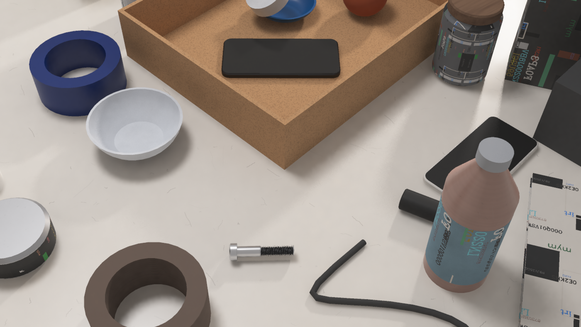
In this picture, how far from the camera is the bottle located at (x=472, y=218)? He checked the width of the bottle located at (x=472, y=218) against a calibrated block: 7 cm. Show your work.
True size ~ 7.0 cm (from the question)
Opposite edges: (440, 200), (507, 228)
Size in the image = sqrt((507 - 440)**2 + (228 - 200)**2) = 73 px
Focal length ~ 680 px
Depth = focal length * true size / size in the image = 680 * 7.0 / 73 = 65.2 cm
